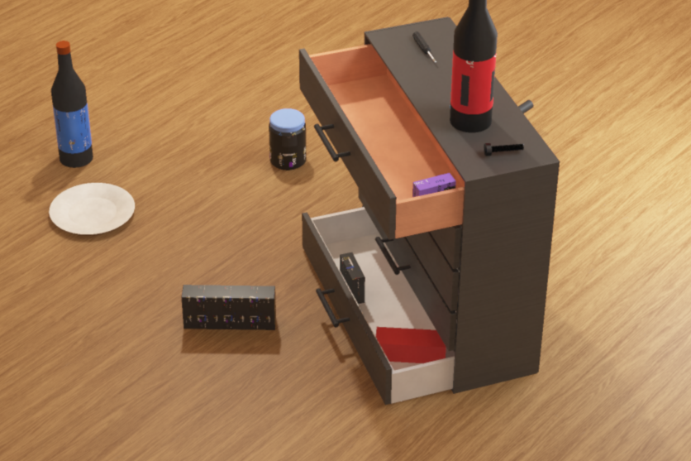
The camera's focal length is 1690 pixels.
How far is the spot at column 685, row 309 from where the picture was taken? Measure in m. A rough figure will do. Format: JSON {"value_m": 3.4}
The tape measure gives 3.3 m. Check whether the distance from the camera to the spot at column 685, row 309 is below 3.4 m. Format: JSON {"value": true}
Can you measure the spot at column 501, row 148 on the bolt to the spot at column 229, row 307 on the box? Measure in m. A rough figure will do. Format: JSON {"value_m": 0.7}
